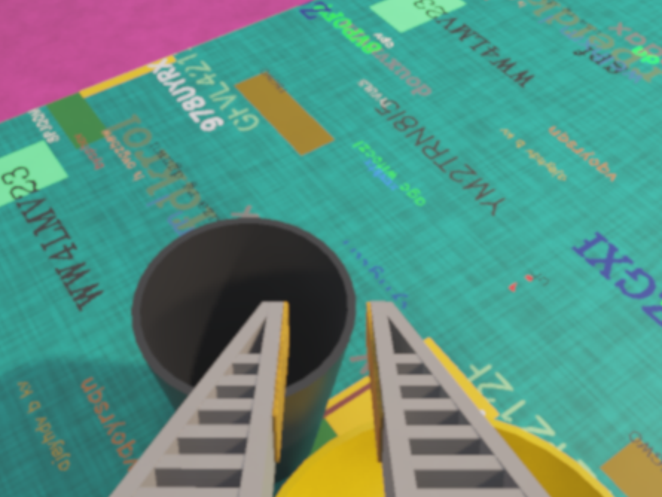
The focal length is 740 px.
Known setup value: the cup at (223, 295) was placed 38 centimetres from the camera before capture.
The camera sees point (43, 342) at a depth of 45 centimetres.
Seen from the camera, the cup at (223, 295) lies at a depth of 38 centimetres.
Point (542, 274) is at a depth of 49.7 centimetres.
